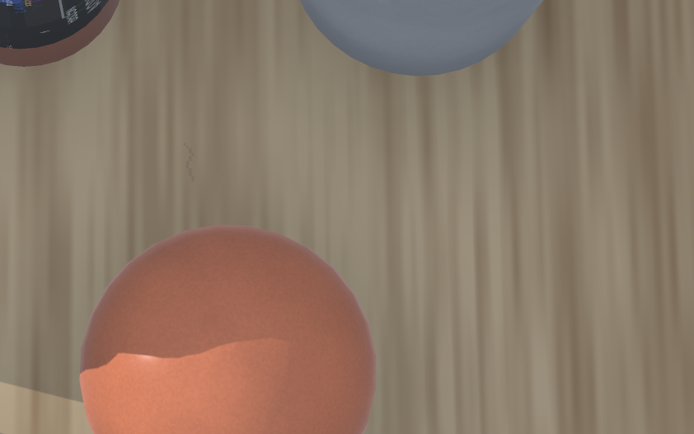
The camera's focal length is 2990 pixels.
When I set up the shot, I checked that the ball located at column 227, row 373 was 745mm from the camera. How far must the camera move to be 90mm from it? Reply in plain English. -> It works out to 655mm.
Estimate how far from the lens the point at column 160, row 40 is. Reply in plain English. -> Depth: 845mm.
